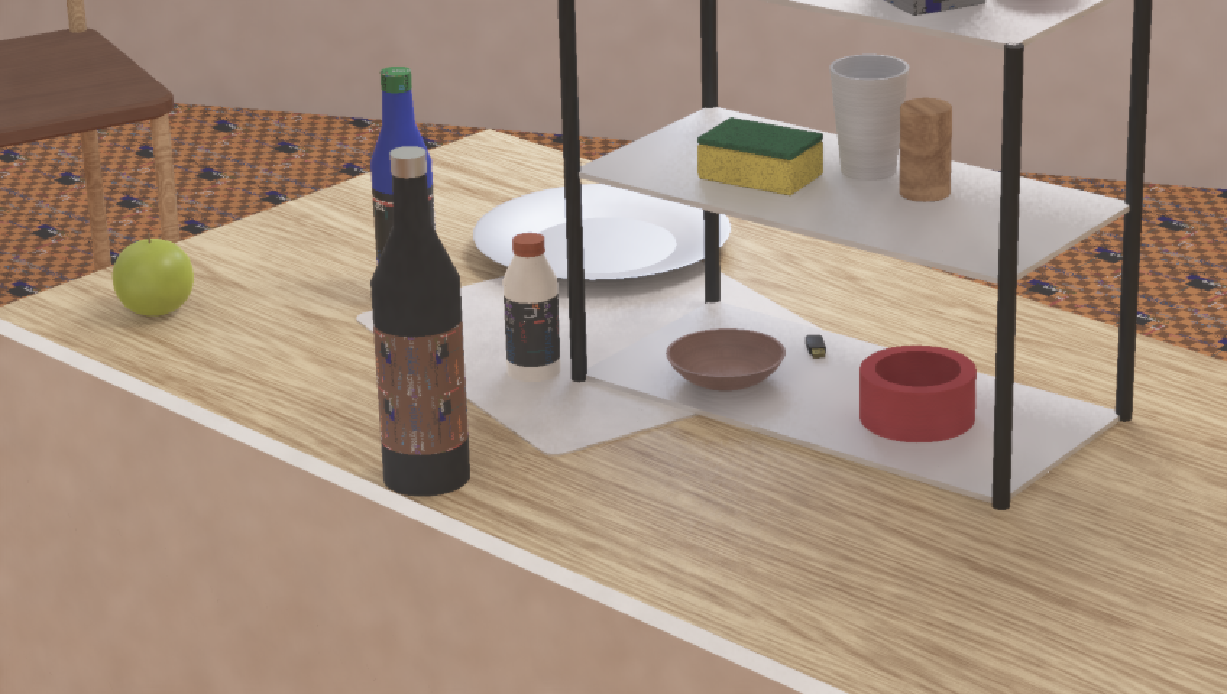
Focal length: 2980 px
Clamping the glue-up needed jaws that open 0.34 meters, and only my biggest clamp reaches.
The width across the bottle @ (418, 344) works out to 0.07 meters.
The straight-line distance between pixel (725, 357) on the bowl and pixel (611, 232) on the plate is 0.36 meters.
